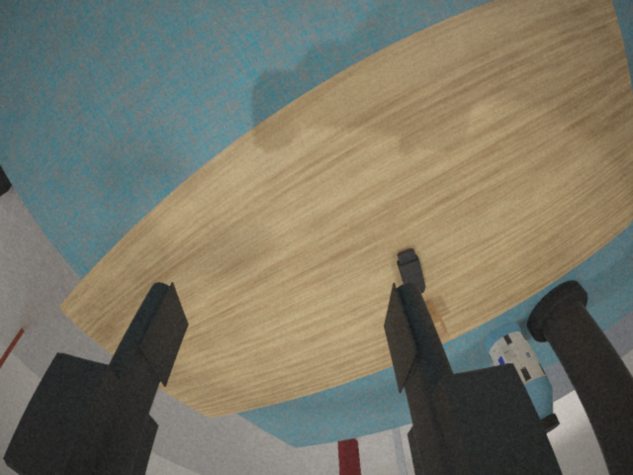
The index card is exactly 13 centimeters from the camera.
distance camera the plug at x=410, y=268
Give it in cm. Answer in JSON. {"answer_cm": 22.6}
